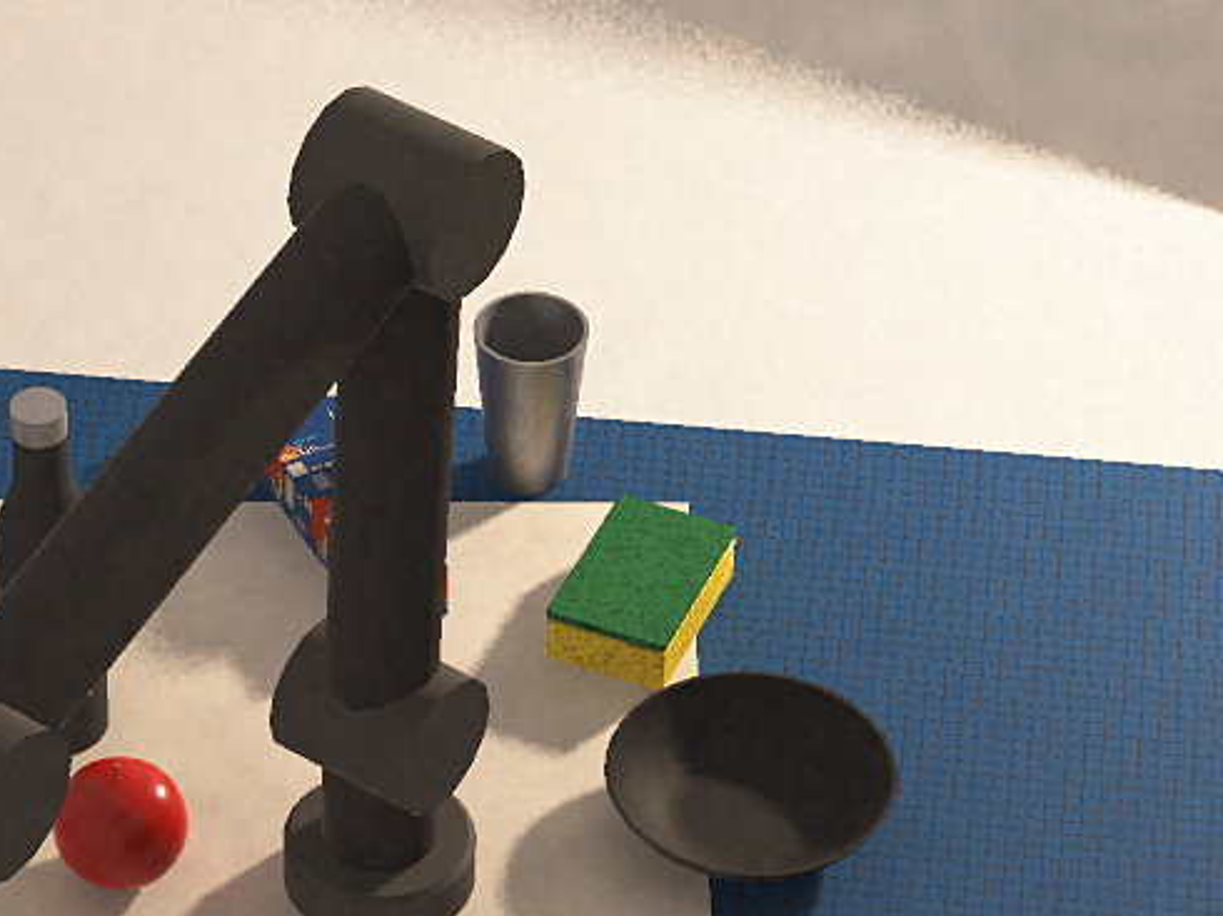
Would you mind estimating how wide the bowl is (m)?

That'd be about 0.16 m.

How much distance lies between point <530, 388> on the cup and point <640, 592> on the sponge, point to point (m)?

Around 0.14 m, point to point.

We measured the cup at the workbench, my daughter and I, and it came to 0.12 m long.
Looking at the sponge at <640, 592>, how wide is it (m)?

0.08 m

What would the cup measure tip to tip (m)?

It's 0.12 m, as stated.

